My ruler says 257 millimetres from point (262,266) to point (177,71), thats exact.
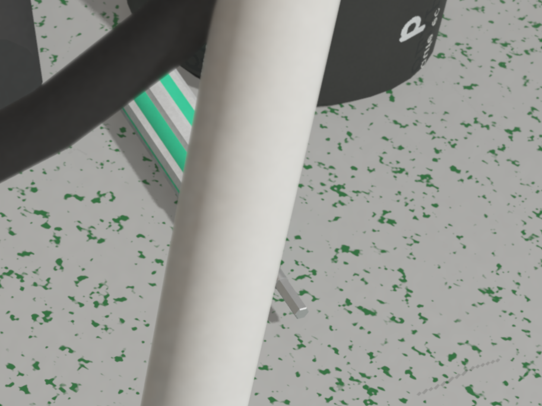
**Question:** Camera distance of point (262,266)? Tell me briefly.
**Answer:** That's 209 millimetres.

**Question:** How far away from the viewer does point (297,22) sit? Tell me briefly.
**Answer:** 190 millimetres.

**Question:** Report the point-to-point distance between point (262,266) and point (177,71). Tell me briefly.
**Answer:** It comes to 257 millimetres.

